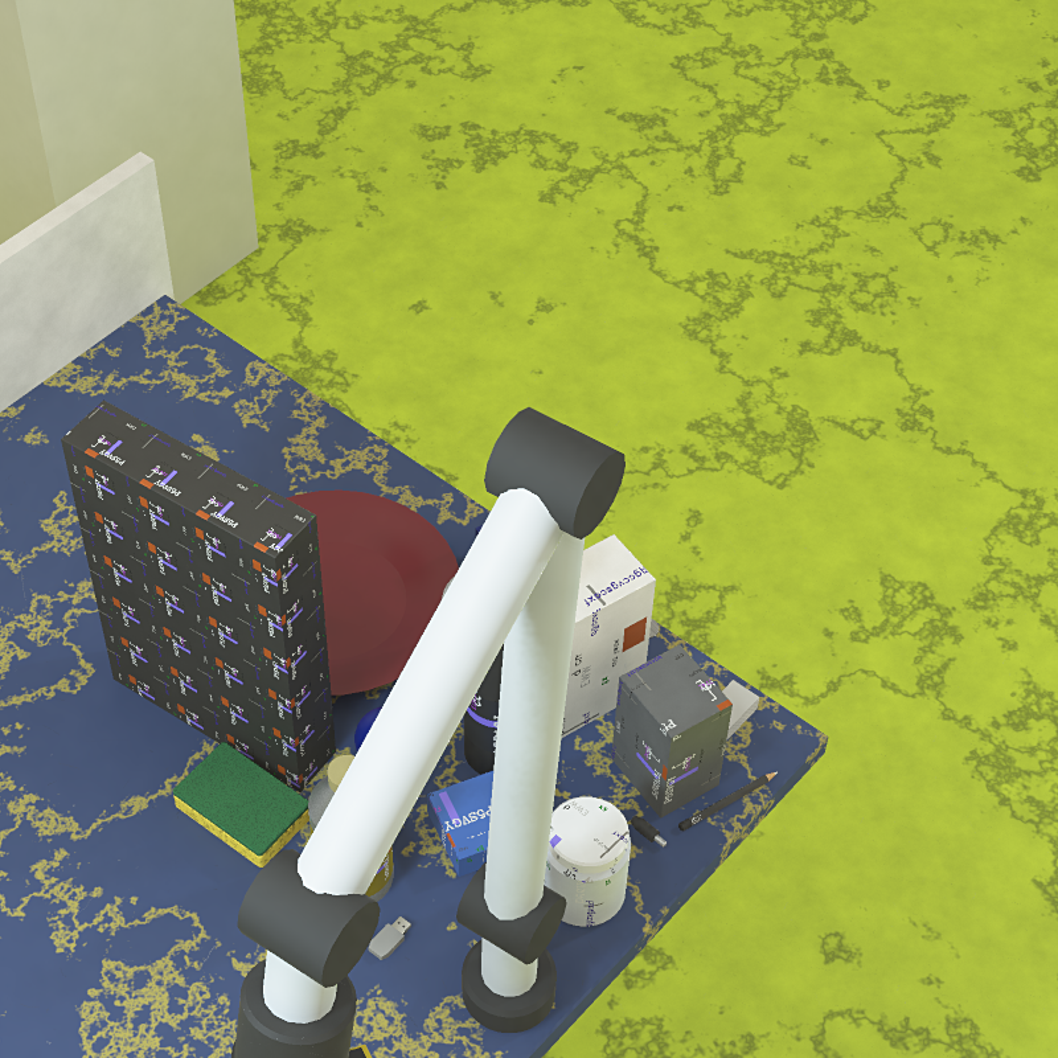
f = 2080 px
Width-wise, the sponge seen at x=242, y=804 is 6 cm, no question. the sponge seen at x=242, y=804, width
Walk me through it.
Actual size ≈ 6.0 cm (given)
There's nothing to calculate: the width is 6.0 cm.
